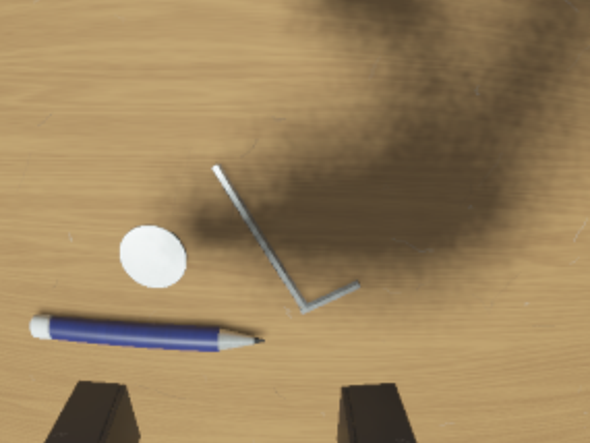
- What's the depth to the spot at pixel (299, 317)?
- 0.177 metres
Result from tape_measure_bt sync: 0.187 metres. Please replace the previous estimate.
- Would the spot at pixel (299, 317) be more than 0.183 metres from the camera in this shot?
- yes
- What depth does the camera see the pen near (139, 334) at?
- 0.179 metres
